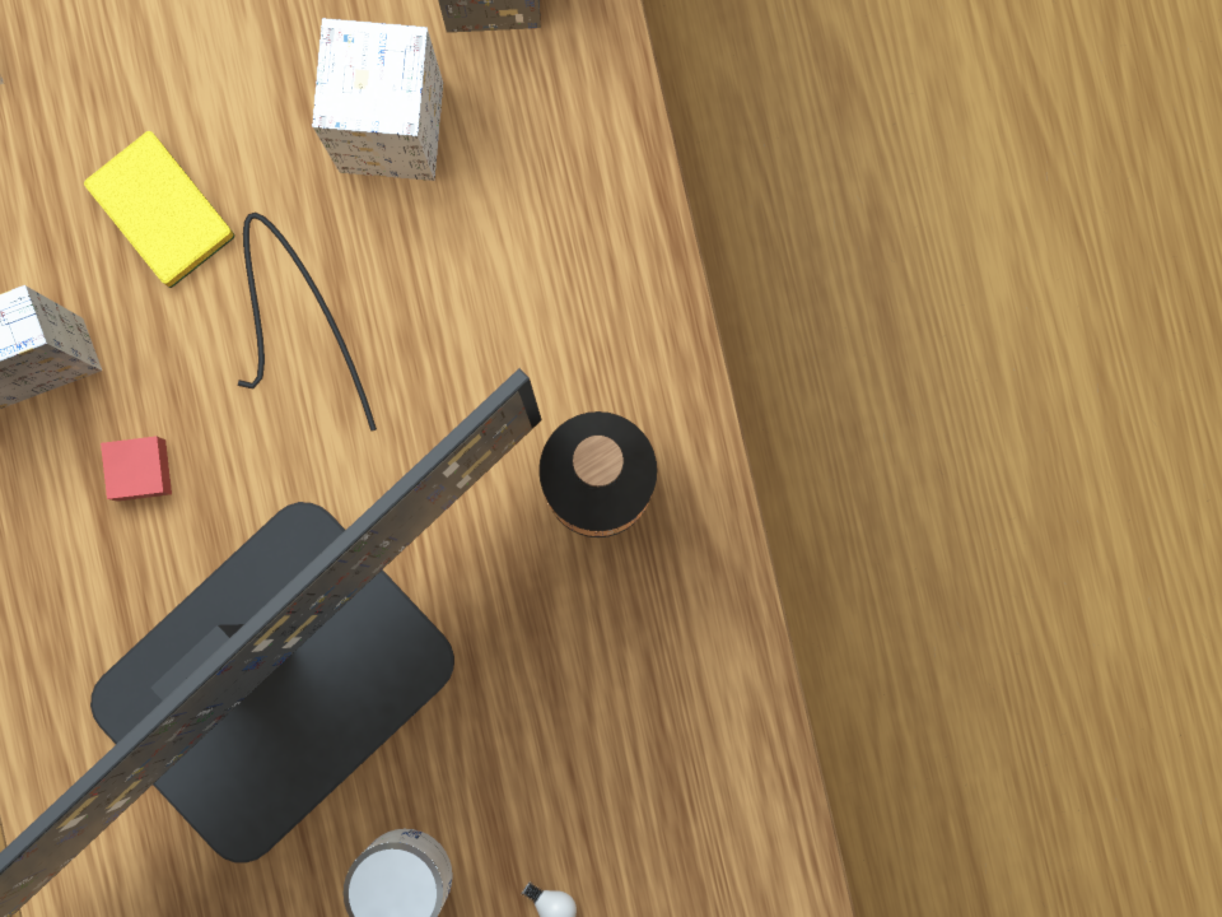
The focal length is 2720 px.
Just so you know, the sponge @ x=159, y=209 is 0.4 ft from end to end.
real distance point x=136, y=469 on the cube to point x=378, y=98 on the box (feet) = 1.3
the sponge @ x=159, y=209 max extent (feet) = 0.4
